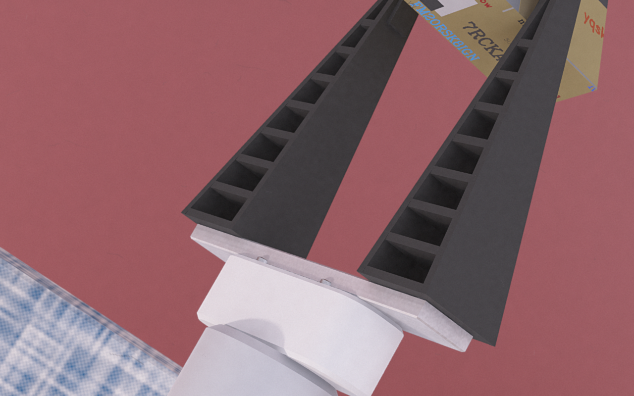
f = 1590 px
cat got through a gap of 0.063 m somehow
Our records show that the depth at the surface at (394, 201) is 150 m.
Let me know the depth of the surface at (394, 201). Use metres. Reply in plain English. I think there's been a mix-up: it looks like 1.352 m, not 150 m.
